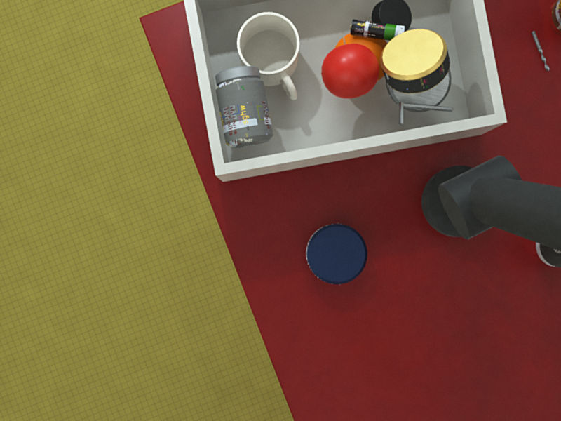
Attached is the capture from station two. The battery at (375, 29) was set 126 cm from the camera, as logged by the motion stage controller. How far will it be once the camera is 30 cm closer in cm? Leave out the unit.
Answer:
96
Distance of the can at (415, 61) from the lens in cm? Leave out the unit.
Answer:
120
